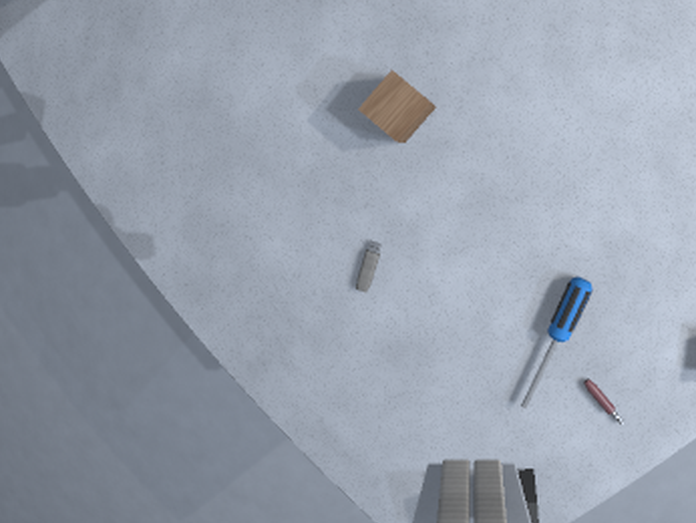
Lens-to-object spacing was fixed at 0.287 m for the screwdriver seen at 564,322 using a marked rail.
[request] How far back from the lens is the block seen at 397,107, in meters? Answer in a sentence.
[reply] Seen from the camera, the block seen at 397,107 lies at a depth of 0.277 m.
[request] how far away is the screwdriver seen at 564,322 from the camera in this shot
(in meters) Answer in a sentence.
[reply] Along the camera's viewing axis, the screwdriver seen at 564,322 is 0.287 m out.
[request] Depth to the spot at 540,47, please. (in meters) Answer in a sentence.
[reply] Along the camera's viewing axis, the spot at 540,47 is 0.276 m out.
